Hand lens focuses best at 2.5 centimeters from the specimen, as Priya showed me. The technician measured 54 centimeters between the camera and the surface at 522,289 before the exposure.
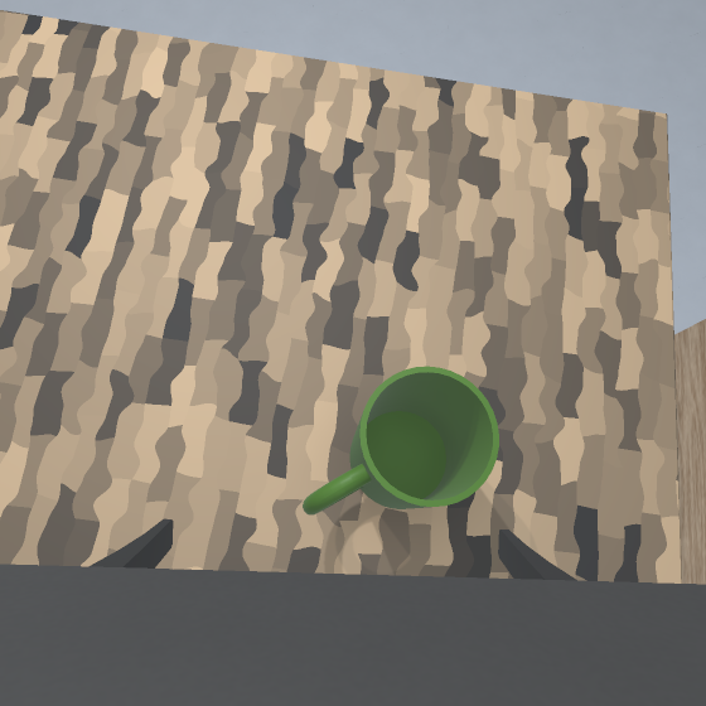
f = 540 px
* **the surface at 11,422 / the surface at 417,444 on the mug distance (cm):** 36
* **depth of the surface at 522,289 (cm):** 54
